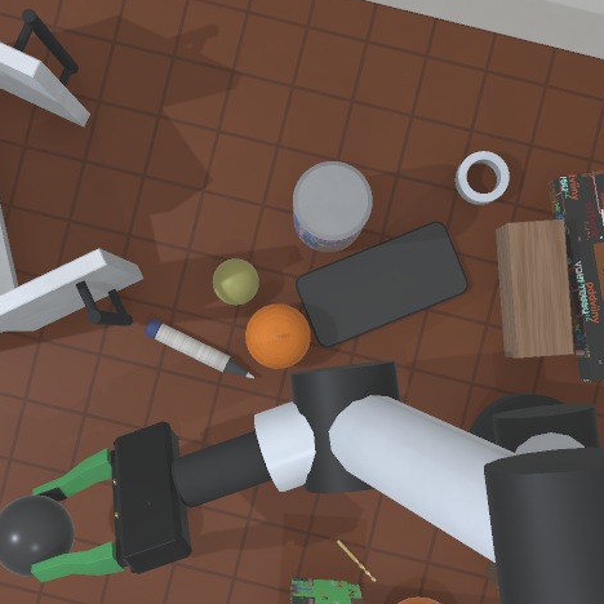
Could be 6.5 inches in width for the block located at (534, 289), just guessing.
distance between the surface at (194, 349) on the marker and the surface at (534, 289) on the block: 12.4 inches
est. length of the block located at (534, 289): 4.7 inches
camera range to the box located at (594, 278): 35 inches
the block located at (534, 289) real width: 2.4 inches
